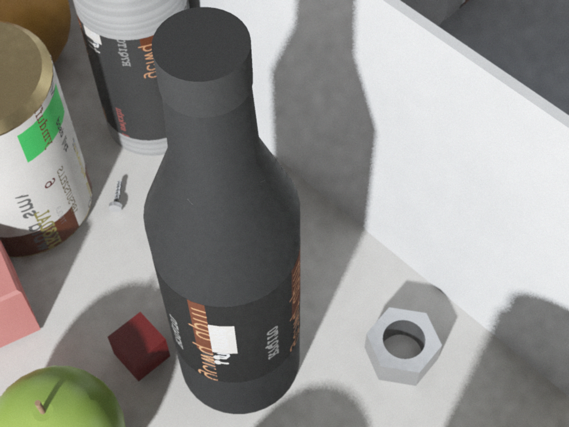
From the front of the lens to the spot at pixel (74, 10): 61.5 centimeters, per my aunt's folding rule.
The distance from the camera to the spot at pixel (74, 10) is 61.5 centimeters.
